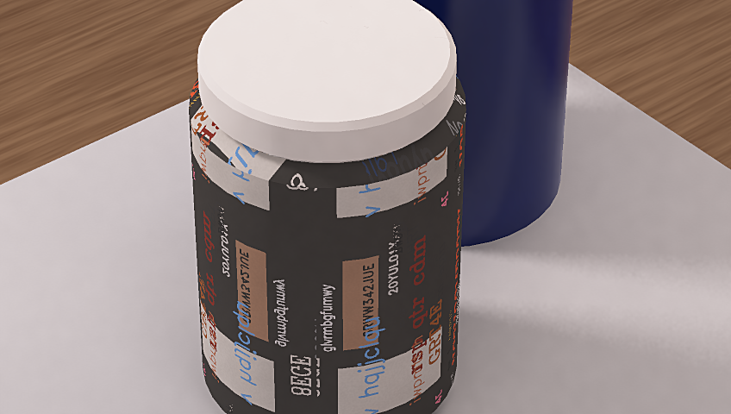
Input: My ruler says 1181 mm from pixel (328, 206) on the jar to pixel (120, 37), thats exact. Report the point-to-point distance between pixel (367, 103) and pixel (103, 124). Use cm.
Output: 109.9 centimeters
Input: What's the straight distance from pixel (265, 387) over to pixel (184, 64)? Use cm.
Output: 110.8 centimeters
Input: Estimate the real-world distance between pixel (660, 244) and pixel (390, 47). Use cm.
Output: 14.7 centimeters
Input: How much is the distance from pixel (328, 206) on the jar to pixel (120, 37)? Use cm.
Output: 118.1 centimeters
